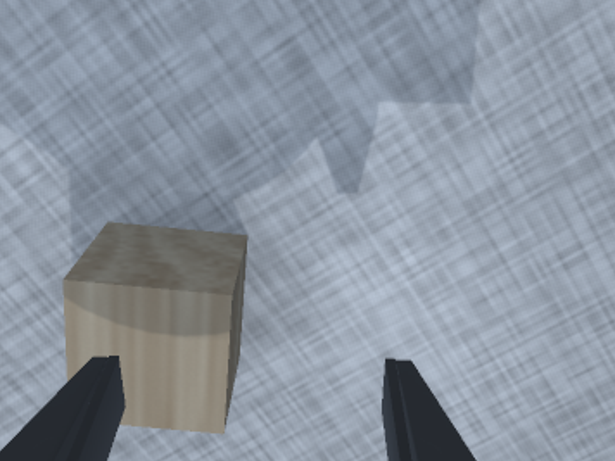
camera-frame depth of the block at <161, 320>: 15.6 cm.
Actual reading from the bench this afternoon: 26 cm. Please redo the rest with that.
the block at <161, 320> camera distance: 26 cm.
